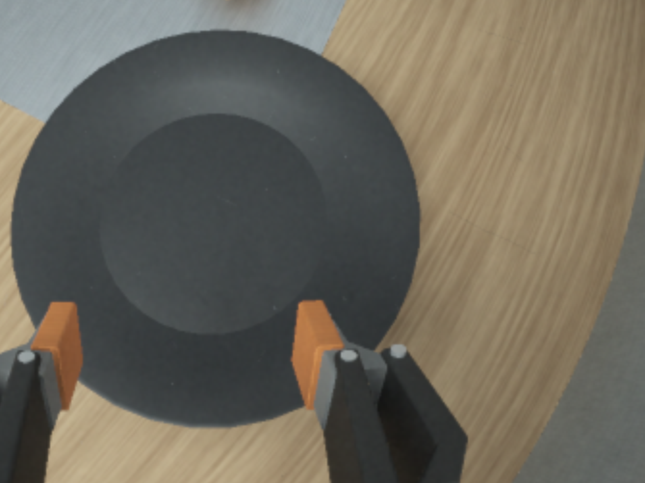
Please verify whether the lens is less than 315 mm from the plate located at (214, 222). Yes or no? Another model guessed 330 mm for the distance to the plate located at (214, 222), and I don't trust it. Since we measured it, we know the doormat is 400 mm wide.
Yes
